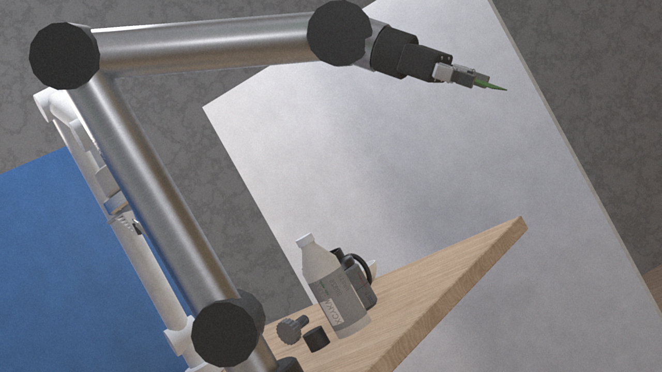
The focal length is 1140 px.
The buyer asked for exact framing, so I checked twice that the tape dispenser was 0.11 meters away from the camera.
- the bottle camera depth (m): 1.86
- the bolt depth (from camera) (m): 2.06
